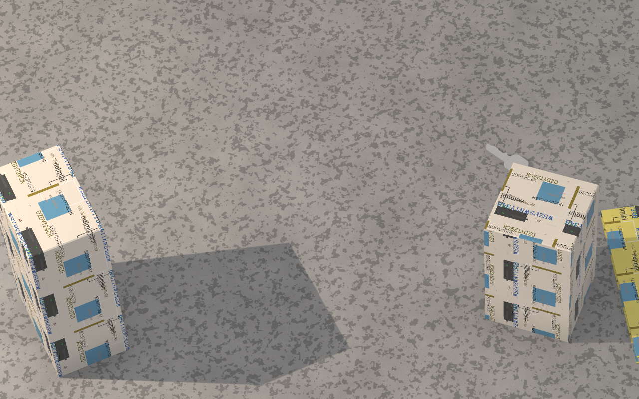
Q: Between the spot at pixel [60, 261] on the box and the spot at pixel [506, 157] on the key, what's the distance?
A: About 1.4ft.
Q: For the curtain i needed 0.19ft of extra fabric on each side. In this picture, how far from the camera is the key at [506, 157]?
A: About 6.9ft.
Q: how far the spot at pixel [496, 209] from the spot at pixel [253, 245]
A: About 0.8ft.
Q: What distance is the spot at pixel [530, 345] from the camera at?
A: About 6.5ft.
